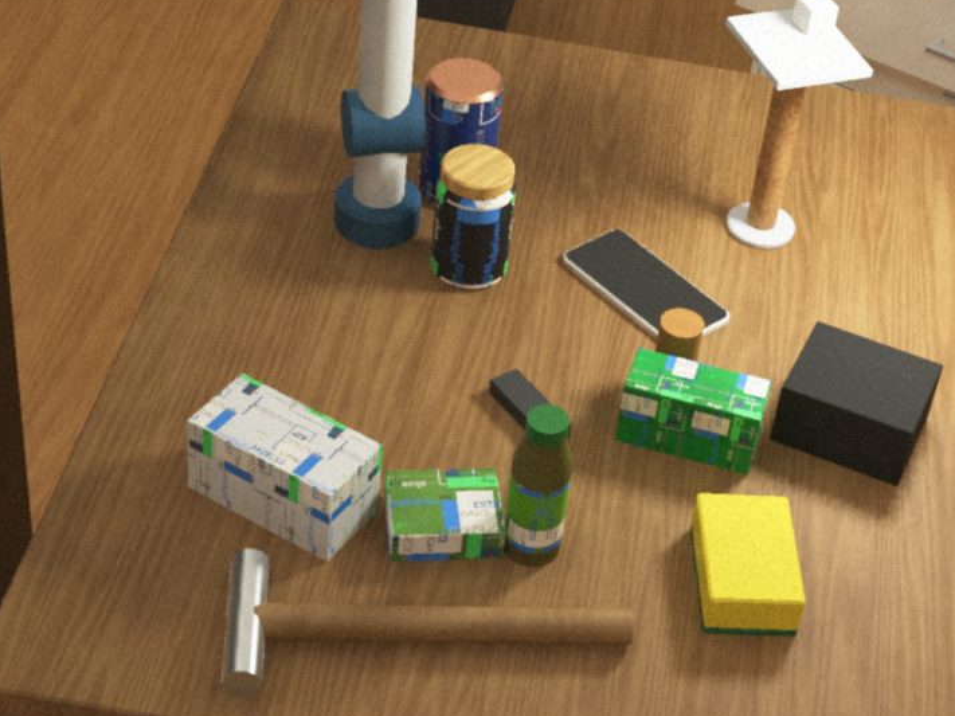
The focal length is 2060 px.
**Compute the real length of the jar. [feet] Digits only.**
0.4

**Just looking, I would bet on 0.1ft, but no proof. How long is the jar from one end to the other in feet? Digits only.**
0.4

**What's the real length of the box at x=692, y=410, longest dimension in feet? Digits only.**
0.4

